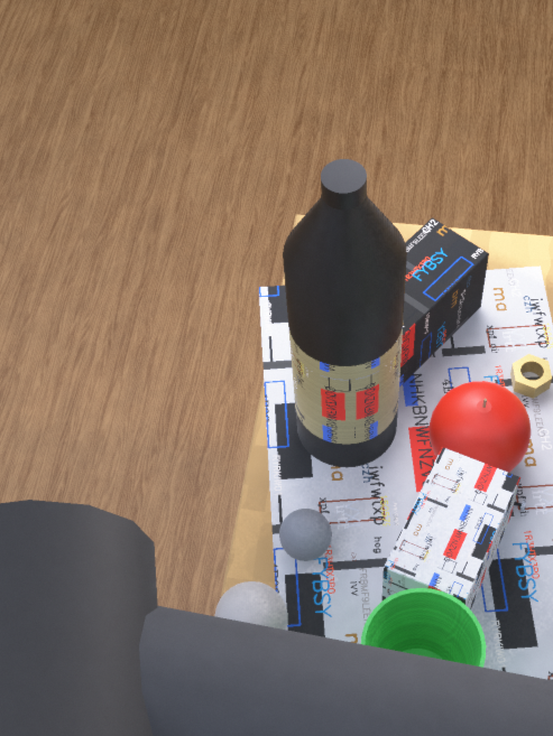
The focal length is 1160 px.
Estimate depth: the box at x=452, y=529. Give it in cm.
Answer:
87.6 centimeters
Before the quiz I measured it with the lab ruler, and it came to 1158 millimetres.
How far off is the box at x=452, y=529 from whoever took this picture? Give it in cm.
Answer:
115.8 centimeters
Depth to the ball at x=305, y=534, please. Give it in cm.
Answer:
121.5 centimeters
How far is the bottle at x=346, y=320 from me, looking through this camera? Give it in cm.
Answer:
108.7 centimeters
